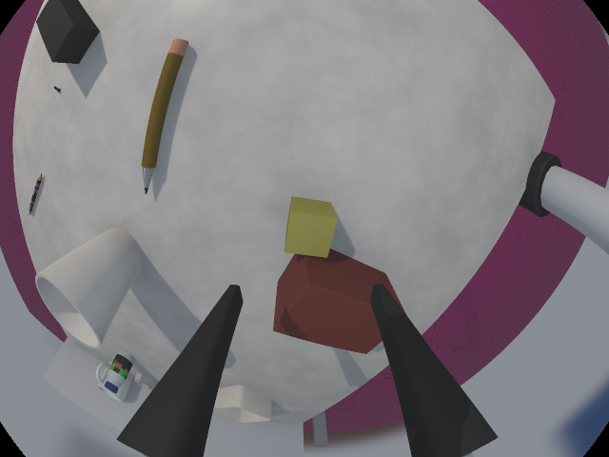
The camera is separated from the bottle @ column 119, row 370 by 274 millimeters.
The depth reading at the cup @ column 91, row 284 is 123 millimeters.
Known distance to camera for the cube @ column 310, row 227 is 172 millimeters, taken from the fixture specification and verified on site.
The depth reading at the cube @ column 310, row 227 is 172 millimeters.
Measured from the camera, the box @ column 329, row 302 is 163 millimeters away.
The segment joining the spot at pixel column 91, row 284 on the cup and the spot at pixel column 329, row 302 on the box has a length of 209 millimeters.
